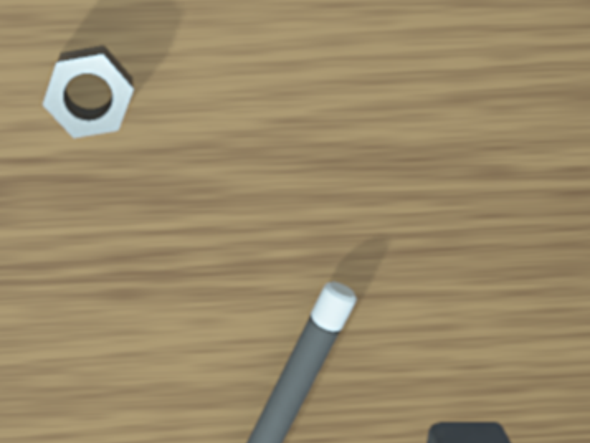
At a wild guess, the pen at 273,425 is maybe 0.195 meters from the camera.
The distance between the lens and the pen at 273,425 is 0.264 meters.
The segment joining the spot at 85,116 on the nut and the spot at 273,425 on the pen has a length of 0.106 meters.
